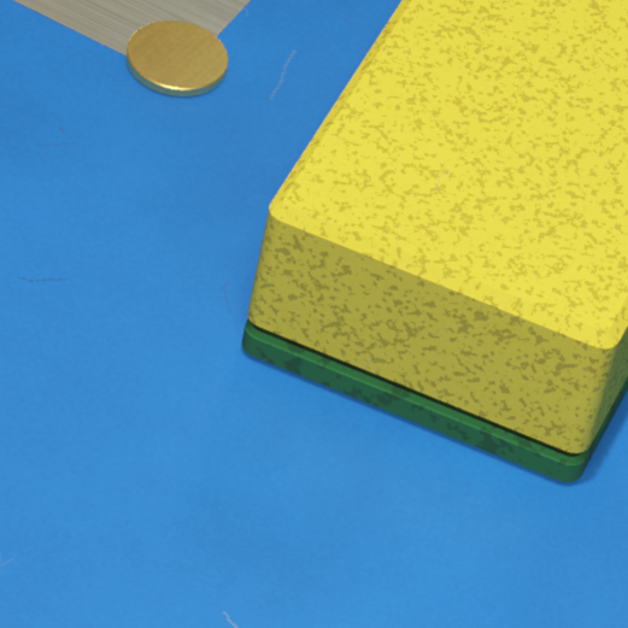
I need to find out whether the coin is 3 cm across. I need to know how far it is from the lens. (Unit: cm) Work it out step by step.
True size: about 1.8 cm
Edges: (126, 48), (227, 68)
Size in pixels = sqrt((227 - 126)^2 + (68 - 48)^2) = 103 px
Focal length: about 5150 px
Depth = focal length * true size / size in pixels = 5150 * 1.8 / 103 = 90.0 cm
